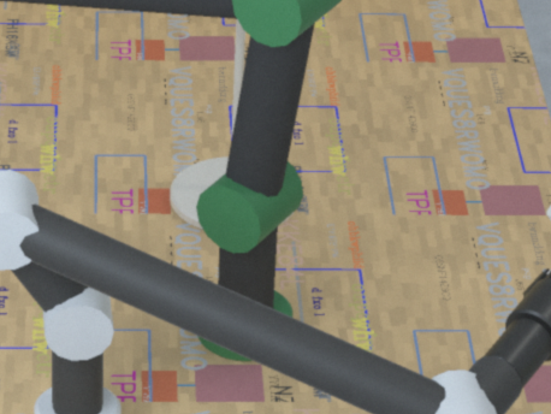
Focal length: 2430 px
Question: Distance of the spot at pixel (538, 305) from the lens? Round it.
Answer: 229 cm

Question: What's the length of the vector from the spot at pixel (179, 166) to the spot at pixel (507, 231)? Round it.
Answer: 39 cm

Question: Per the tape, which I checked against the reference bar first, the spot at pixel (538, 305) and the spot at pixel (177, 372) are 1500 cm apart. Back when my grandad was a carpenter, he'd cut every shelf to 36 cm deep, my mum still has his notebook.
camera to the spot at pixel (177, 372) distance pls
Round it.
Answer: 253 cm

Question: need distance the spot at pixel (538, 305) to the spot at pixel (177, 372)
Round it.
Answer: I think there's been a mix-up: it looks like 43 cm, not 1500 cm.

